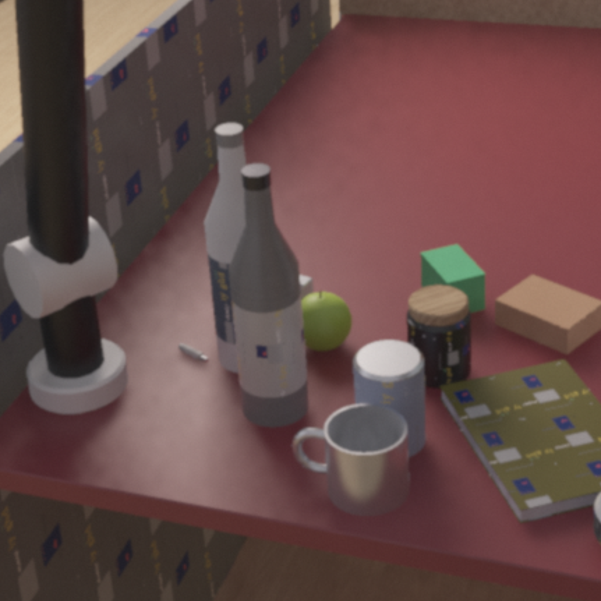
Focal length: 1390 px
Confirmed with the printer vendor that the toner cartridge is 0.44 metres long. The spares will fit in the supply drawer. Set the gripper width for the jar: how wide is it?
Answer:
0.07 metres wide.
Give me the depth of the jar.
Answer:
The jar sits about 1.55 metres away.
